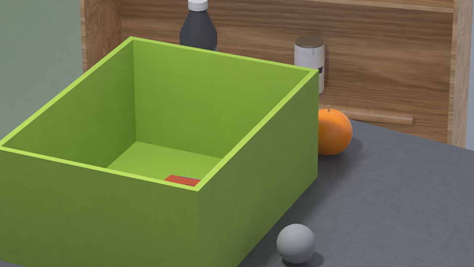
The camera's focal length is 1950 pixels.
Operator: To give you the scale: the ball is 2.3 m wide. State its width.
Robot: I think there's been a mix-up: it looks like 0.05 m, not 2.3 m.
